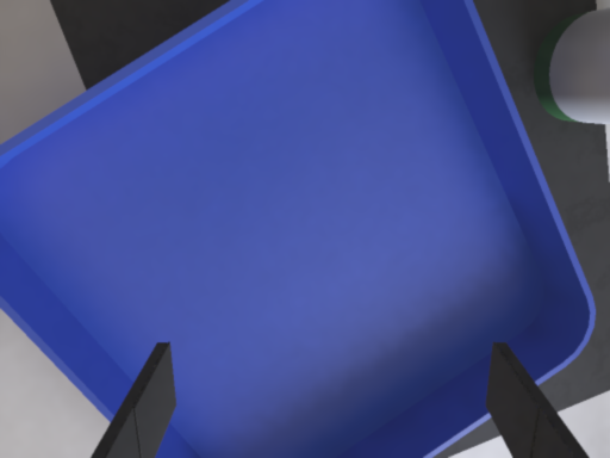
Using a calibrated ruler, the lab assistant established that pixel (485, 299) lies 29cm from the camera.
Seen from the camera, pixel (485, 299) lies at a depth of 29cm.
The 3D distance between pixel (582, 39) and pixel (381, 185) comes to 11.5cm.
